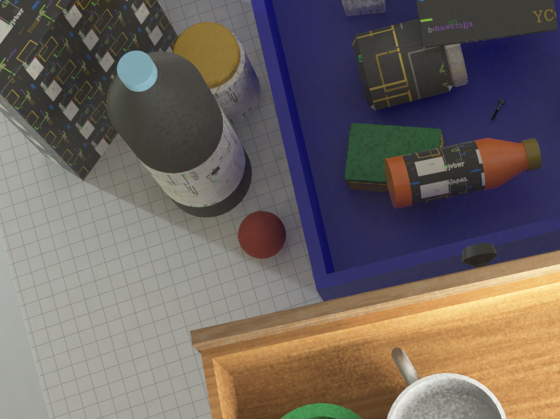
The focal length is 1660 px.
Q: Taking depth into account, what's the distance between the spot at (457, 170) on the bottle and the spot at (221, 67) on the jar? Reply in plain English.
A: The 3D distance between the spot at (457, 170) on the bottle and the spot at (221, 67) on the jar comes to 0.24 meters.
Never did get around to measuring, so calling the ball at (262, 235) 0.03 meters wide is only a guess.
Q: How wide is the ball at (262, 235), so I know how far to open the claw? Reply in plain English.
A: Edge to edge, the ball at (262, 235) spans 0.05 meters.
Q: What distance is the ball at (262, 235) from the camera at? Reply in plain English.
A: Relative to the camera, the ball at (262, 235) sits at a depth of 1.58 meters.
